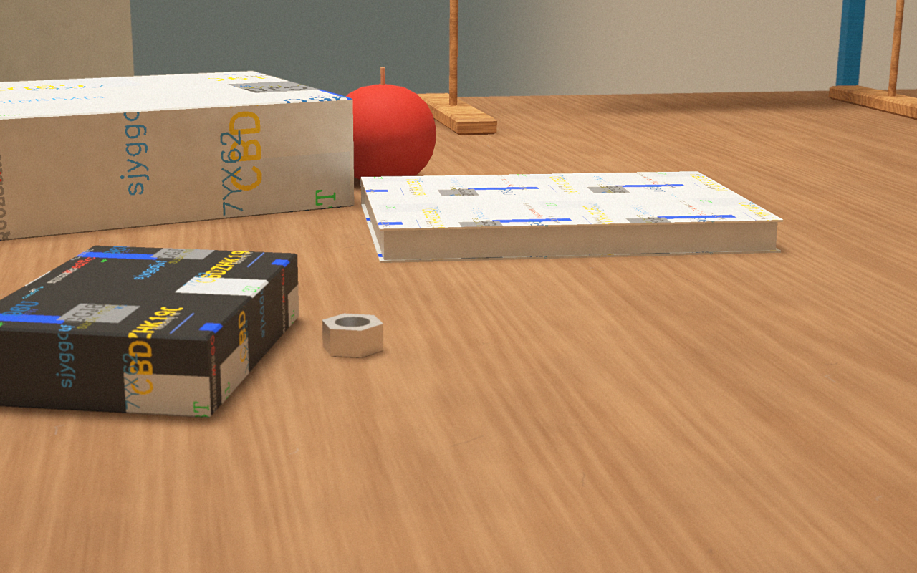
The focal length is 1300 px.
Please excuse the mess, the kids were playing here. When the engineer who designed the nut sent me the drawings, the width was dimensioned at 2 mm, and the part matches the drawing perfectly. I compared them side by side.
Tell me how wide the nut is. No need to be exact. It looks closer to 2 cm, so I'd double-check that 2 mm.
